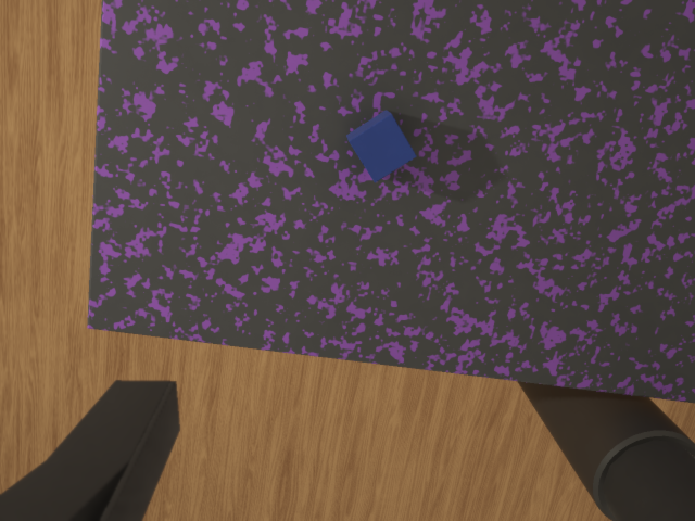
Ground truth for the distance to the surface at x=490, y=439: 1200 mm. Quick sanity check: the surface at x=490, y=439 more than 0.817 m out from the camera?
Yes.
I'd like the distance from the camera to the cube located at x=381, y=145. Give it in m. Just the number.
0.336
